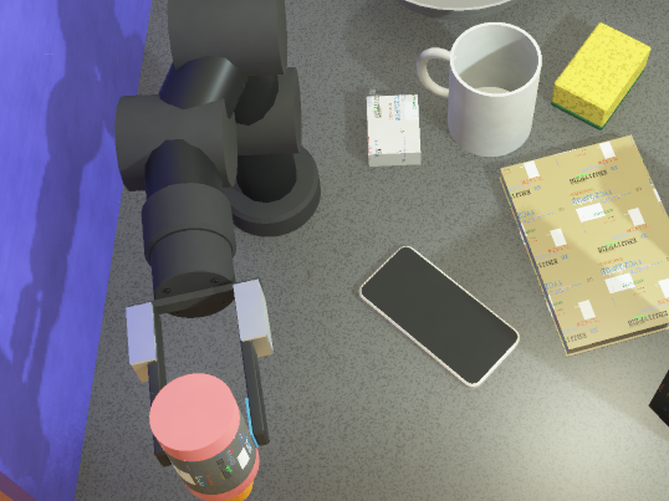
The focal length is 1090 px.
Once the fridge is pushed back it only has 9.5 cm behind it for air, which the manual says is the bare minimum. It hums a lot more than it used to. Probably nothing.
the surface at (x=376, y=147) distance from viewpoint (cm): 107.9
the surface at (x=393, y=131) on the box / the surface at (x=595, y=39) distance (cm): 22.8
